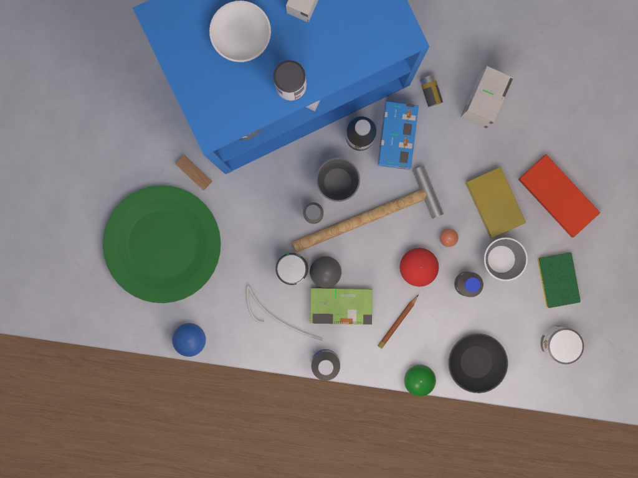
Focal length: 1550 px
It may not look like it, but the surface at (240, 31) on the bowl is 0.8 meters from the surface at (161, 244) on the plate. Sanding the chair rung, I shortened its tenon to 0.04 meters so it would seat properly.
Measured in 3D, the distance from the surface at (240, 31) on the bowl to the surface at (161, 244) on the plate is 0.8 meters.
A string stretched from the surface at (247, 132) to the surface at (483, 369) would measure 0.97 meters.
